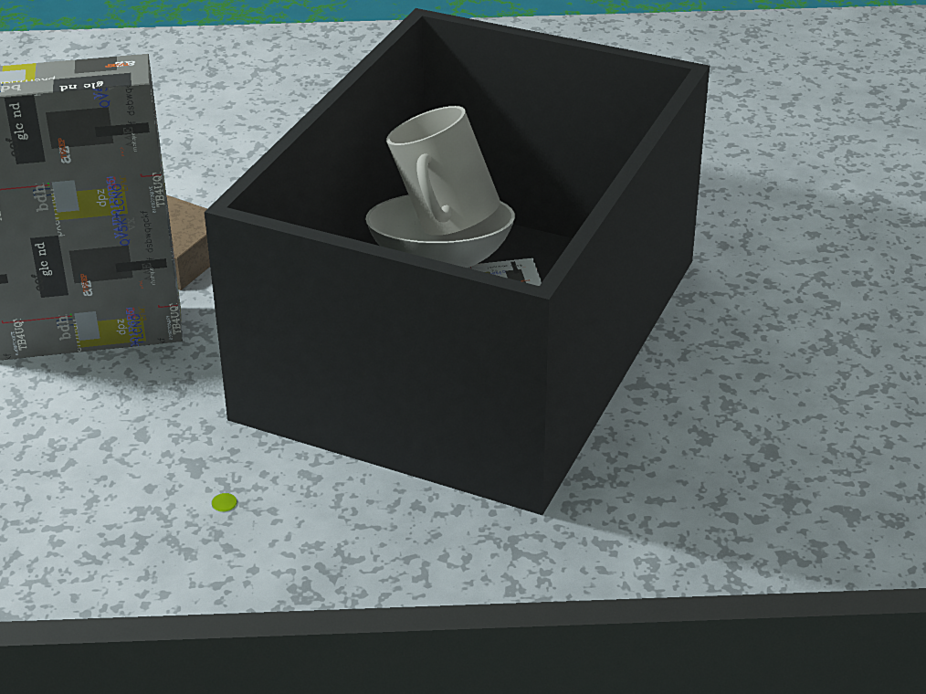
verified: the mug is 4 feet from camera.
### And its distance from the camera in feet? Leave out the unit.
4

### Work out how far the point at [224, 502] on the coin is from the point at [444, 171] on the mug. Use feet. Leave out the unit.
1

